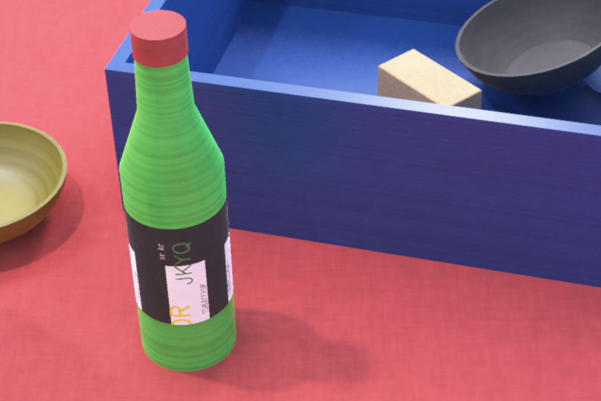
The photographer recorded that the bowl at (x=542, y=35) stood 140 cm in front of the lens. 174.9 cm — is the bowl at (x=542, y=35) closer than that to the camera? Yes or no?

Yes.

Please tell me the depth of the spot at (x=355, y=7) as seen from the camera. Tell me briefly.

The depth is 151.1 cm.

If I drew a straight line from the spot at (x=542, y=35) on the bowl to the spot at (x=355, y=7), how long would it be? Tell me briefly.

It comes to 21.9 cm.

